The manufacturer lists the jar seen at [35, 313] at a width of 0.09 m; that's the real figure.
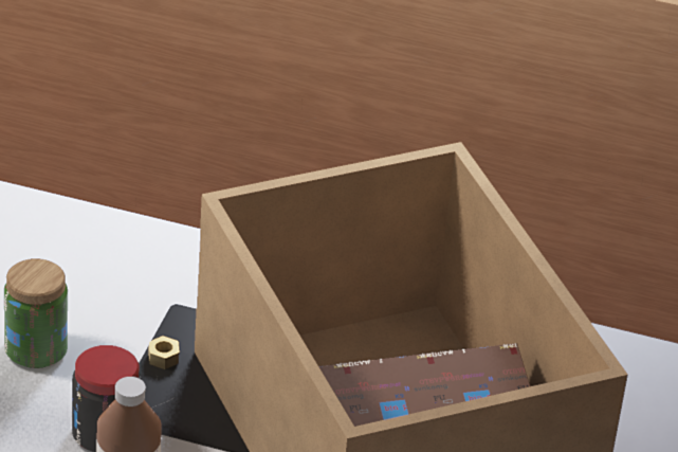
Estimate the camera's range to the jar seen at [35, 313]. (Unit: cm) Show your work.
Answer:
Physical size = 9.0 cm (given)
Endpoints: (4, 313), (67, 313)
Size in the image = 67 - 4 = 63 px
Focal length ~ 2770 px
Depth = focal length * physical size / size in the image = 2770 * 9.0 / 63 = 395.7 cm
